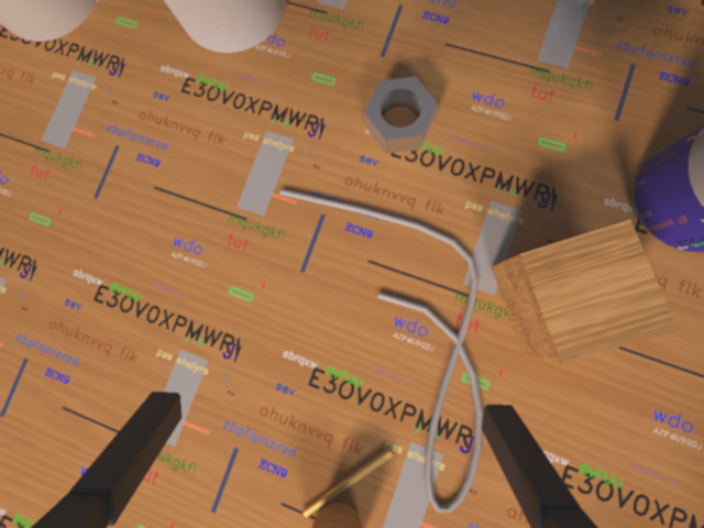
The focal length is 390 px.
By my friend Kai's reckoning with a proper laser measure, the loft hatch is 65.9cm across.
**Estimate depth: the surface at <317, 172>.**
25.8cm.

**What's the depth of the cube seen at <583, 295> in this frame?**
18.2cm.

